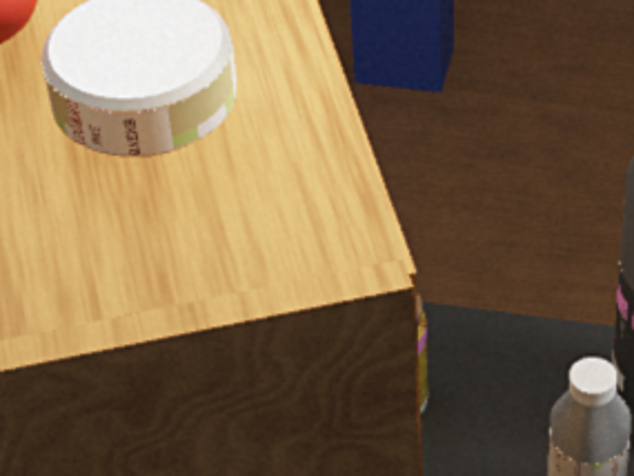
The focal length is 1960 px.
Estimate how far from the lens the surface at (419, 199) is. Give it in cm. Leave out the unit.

280.3

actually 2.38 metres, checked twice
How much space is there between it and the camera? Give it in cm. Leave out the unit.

238

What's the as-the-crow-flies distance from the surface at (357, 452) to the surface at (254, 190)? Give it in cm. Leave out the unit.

10.9

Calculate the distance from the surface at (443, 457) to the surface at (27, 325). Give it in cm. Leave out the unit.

53.5

